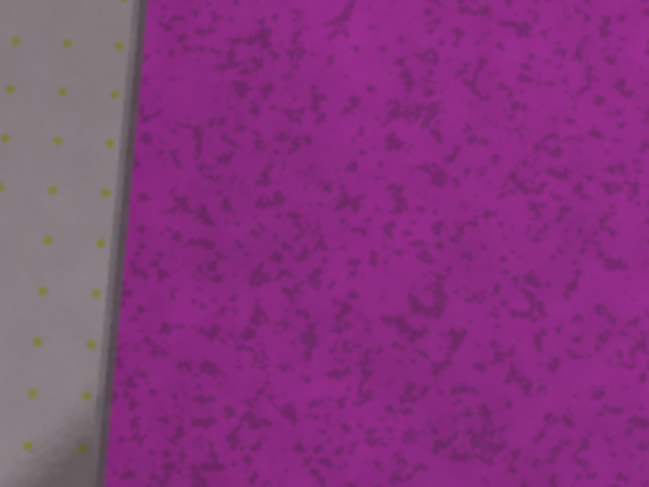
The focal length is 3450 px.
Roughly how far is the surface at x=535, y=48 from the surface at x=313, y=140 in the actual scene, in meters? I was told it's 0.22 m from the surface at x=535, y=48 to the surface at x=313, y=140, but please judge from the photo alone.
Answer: Around 0.14 m, point to point.
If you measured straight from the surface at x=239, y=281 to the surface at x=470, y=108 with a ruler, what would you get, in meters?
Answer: Roughly 0.17 m in a straight line.
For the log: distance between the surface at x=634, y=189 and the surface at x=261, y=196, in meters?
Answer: That's roughly 0.21 m.
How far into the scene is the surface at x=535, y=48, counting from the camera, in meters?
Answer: 2.01 m from the camera.
